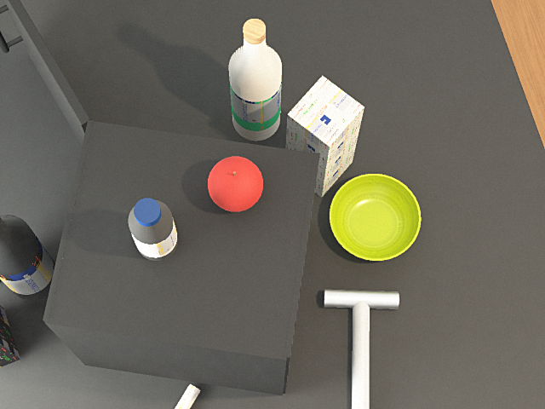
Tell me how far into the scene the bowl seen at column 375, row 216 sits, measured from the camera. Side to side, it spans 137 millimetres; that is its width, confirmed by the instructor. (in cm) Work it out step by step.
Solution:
True span ≈ 13.7 cm (your figure)
Opposite edges: (329, 217), (420, 217)
Span in the image = 420 - 329 = 91 px
Focal length ≈ 1040 px
Distance from the camera = focal length · true span / span in the image = 1040 · 13.7 / 91 = 156.6 cm
